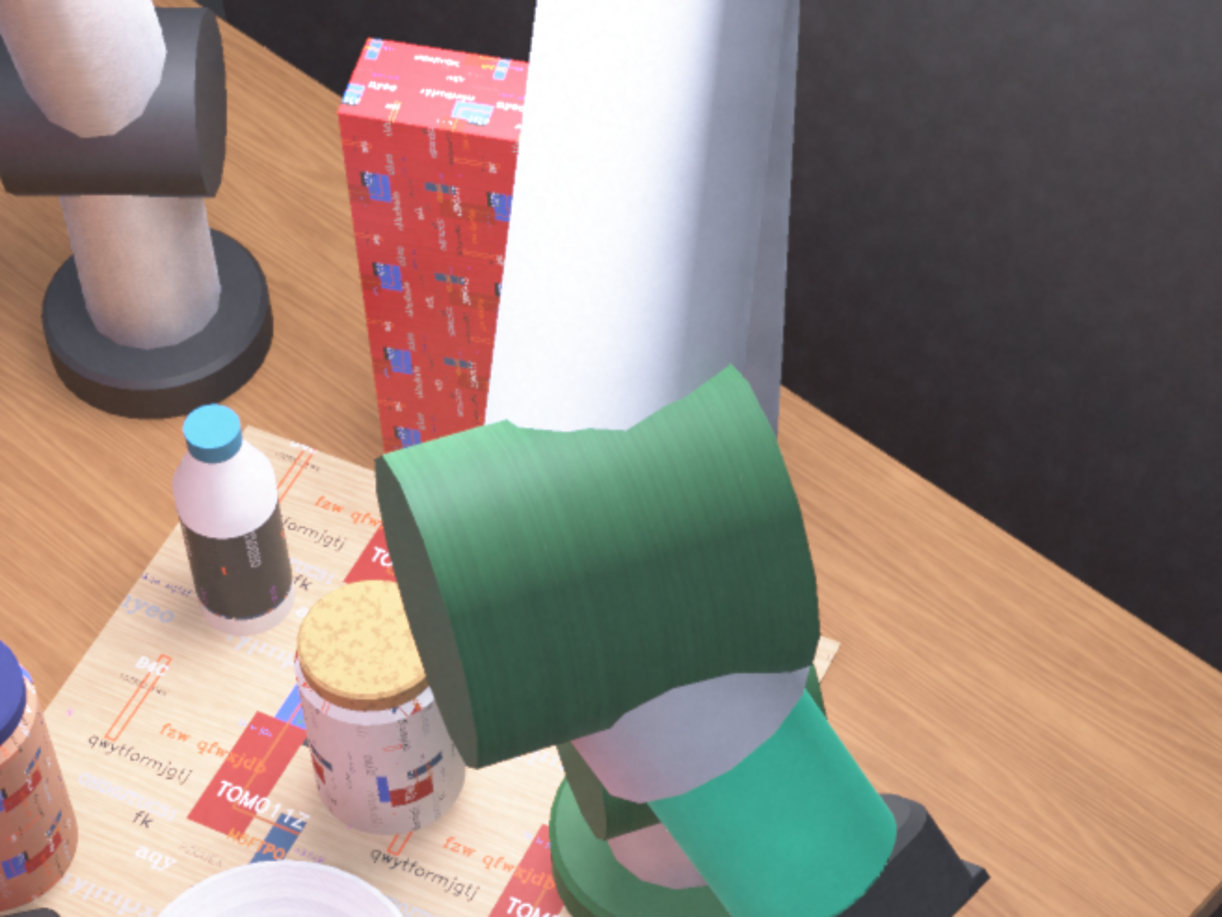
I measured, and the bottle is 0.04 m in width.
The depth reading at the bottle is 1.24 m.
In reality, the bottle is 0.04 m wide.
